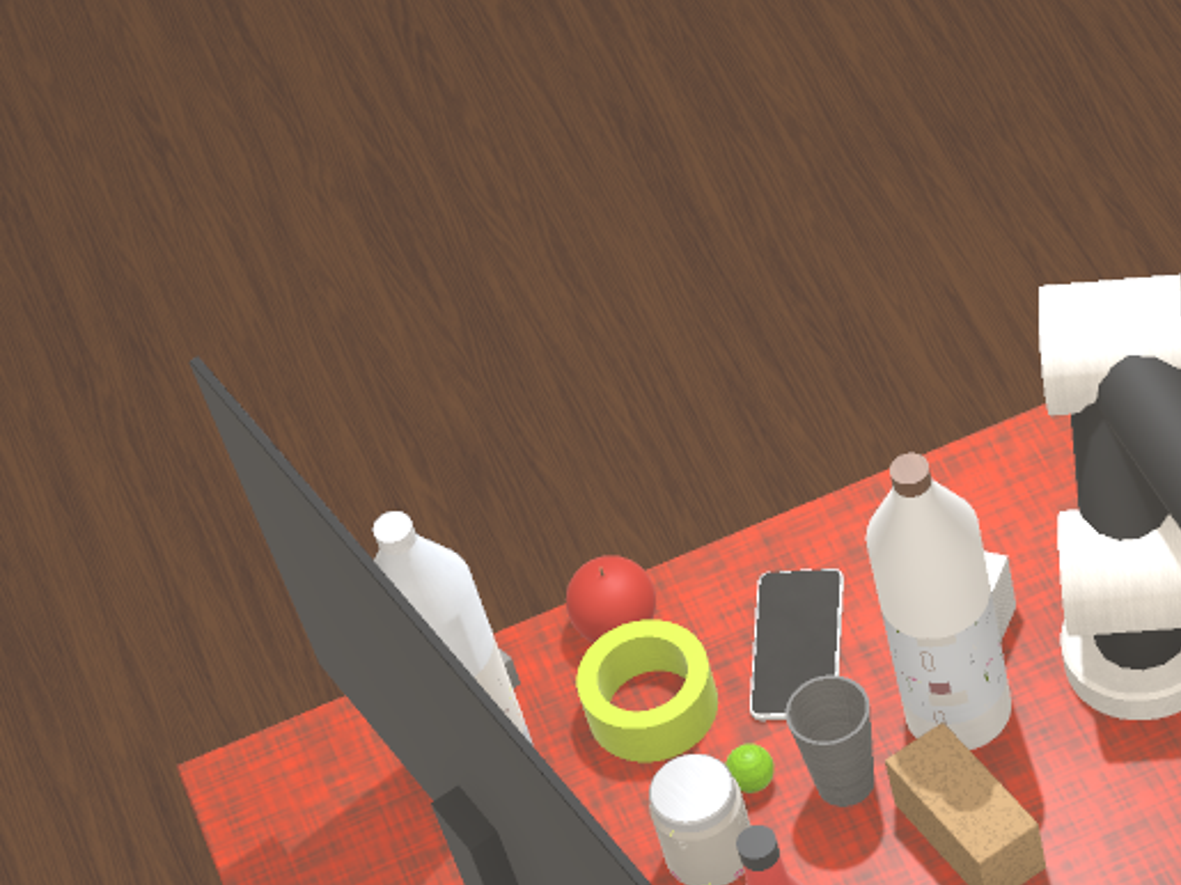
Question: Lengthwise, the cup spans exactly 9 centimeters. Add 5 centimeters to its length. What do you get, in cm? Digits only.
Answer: 14

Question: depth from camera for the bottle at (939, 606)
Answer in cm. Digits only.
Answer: 258

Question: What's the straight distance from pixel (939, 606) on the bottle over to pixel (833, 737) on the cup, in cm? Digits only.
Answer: 16

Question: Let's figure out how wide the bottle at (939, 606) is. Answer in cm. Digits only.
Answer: 7

